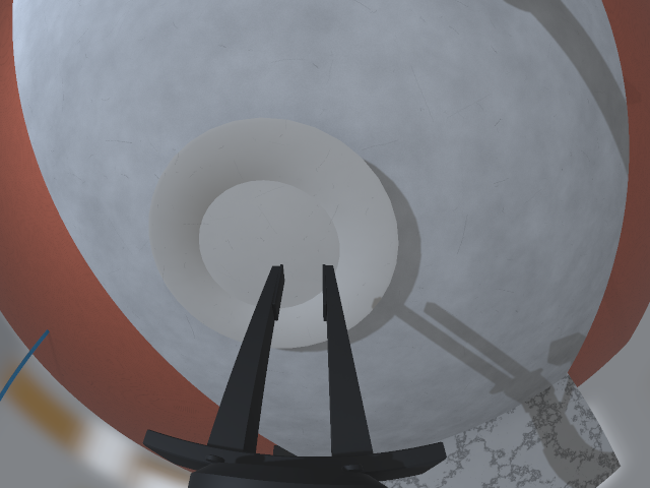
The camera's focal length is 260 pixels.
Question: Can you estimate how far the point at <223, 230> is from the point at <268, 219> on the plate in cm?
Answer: That's roughly 3.7 cm.

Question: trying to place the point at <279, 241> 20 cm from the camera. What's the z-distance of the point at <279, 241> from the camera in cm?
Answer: Approximately 19.1 cm.

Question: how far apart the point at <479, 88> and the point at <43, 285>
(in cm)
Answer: They're about 241.6 cm apart.

